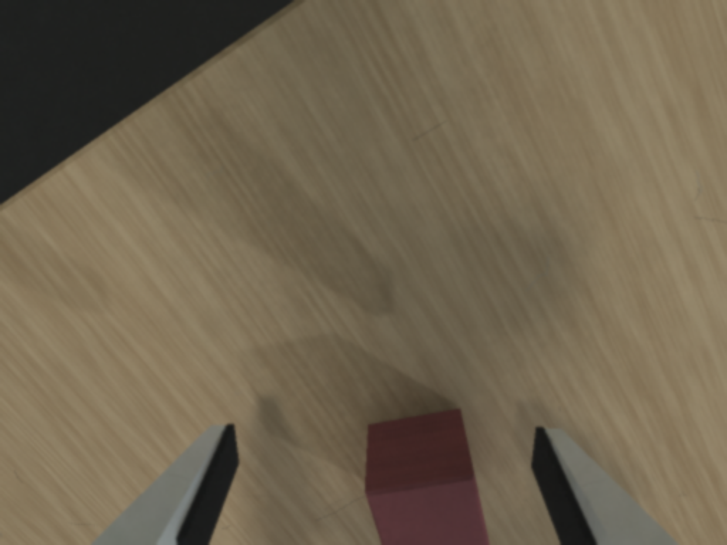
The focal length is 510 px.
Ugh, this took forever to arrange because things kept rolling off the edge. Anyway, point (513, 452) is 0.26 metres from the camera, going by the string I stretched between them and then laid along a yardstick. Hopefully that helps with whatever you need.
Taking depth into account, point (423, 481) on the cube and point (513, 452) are 0.07 metres apart.
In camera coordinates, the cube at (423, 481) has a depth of 0.212 metres.
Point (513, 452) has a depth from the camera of 0.26 metres.
